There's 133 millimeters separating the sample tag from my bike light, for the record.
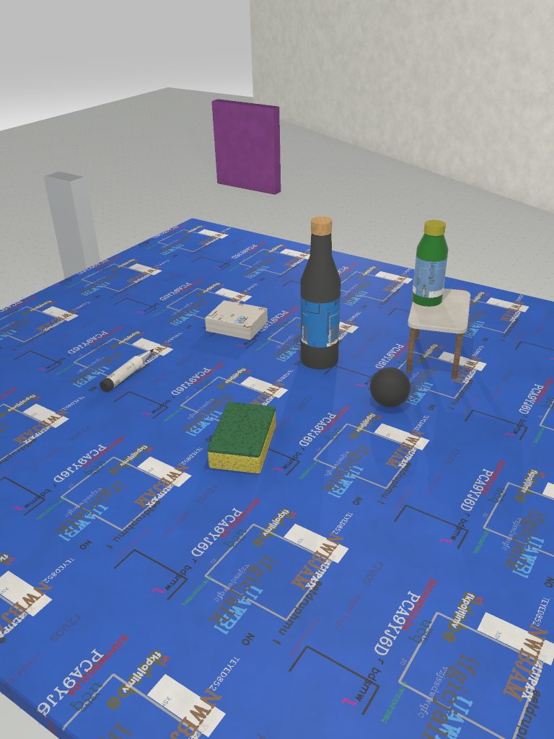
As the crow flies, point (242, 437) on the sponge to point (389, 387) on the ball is 220 millimeters.
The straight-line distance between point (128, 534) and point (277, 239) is 893 millimeters.
